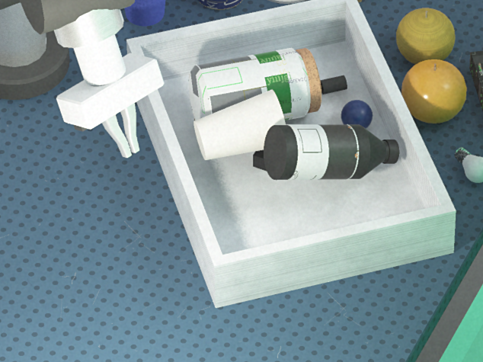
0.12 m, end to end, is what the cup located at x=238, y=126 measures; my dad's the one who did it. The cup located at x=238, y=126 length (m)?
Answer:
0.12 m
